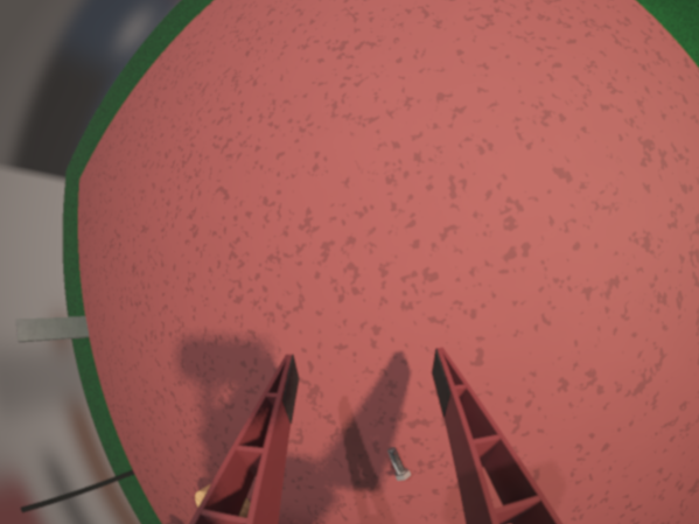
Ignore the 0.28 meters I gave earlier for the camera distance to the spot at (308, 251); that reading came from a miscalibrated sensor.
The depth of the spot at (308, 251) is 0.196 meters.
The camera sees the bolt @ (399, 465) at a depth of 0.156 meters.
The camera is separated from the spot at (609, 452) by 0.107 meters.
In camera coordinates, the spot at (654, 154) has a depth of 0.107 meters.
